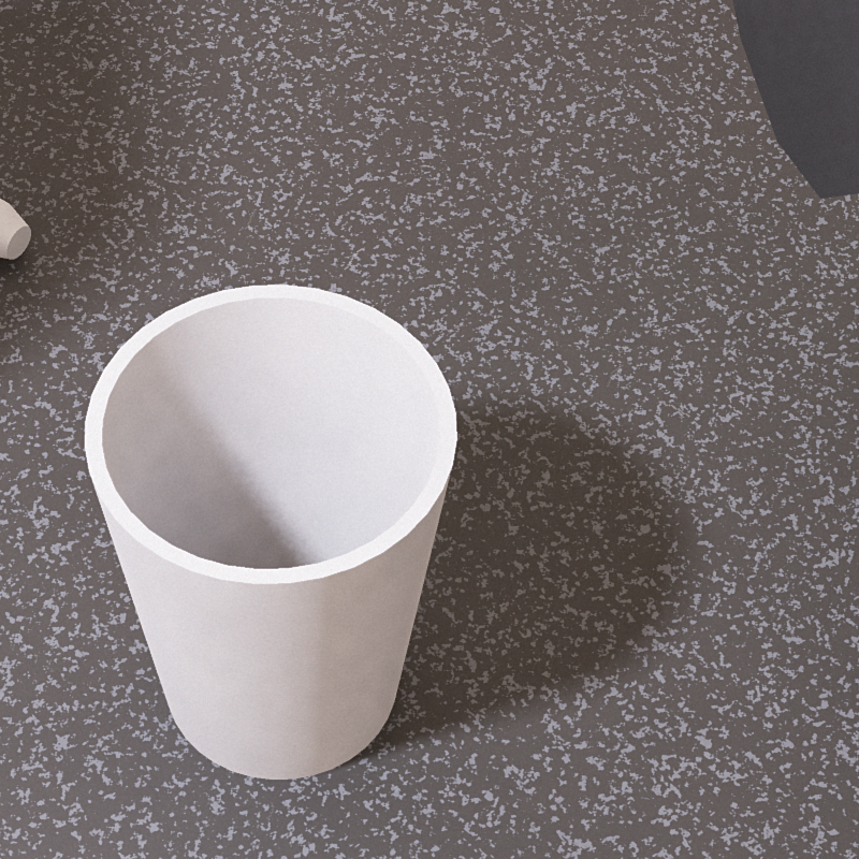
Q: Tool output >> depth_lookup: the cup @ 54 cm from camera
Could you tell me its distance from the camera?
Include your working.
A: Distance from the camera ~ 54.0 cm (from the question)
There's nothing to calculate: the depth is 54.0 cm.
